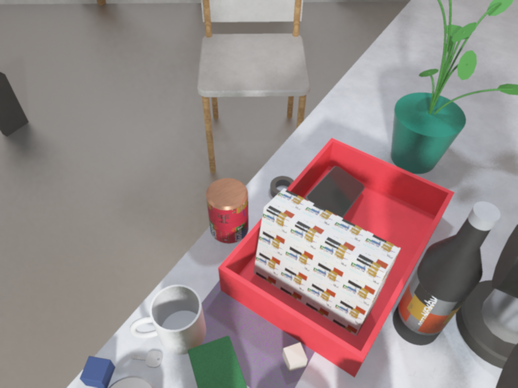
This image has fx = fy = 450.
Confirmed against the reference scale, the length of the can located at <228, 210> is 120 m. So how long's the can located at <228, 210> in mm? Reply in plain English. It looks closer to 124 mm, so I'd double-check that 120 m.
